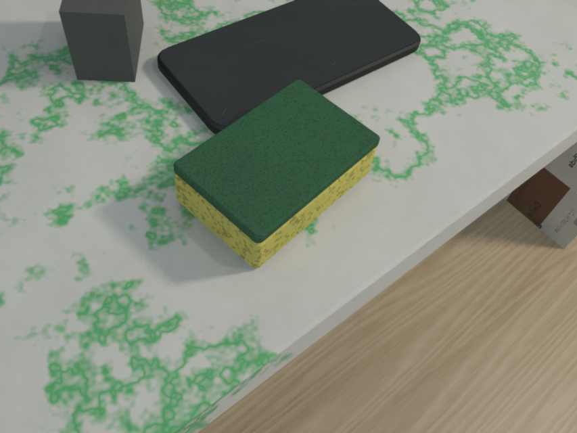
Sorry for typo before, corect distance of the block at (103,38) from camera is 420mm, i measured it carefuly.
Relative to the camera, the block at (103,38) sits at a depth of 420mm.
